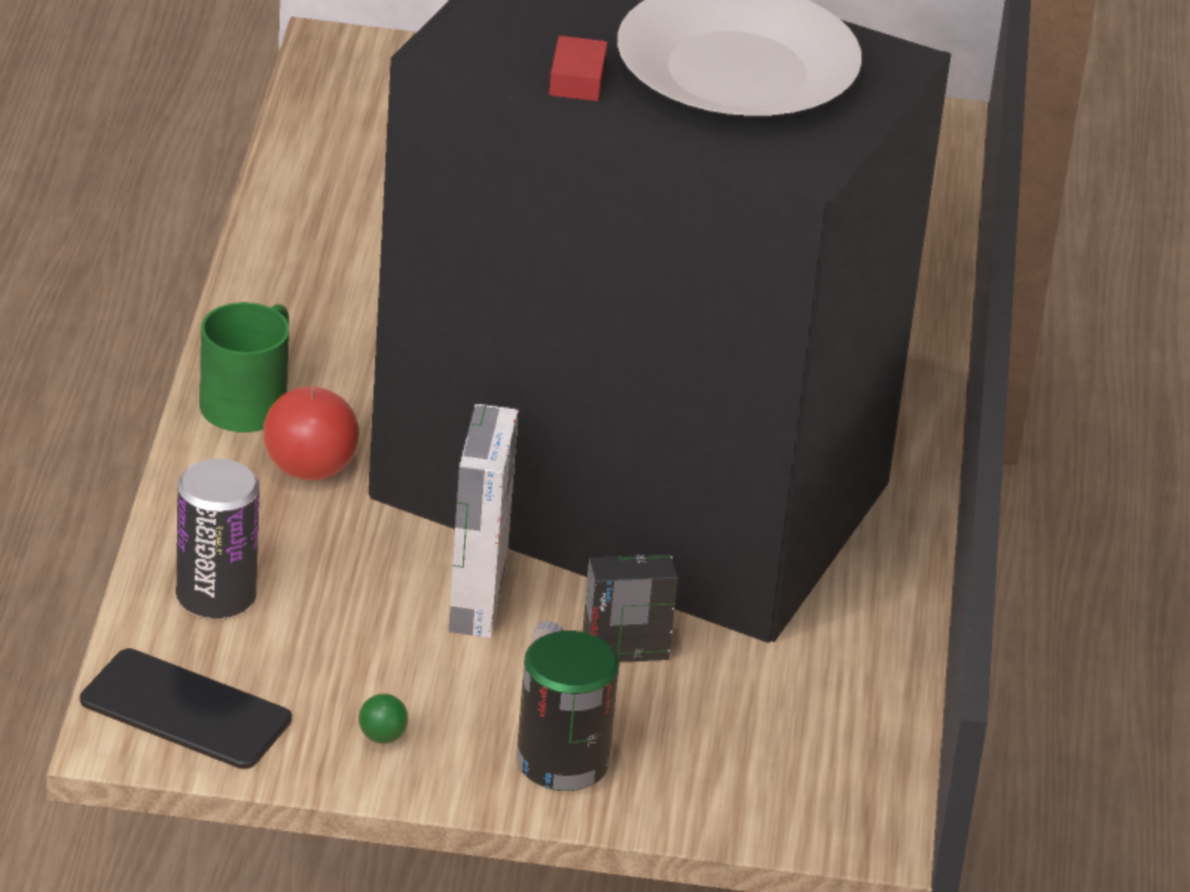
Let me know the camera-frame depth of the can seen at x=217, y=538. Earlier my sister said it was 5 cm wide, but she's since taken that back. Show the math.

True size ≈ 6.5 cm
Opposite edges: (178, 538), (258, 540)
Apparent size = √((258 - 178)² + (540 - 538)²) = 80 px
Focal length ≈ 4300 px
Distance = focal length × true size / apparent size = 4300 × 6.5 / 80 = 349.4 cm
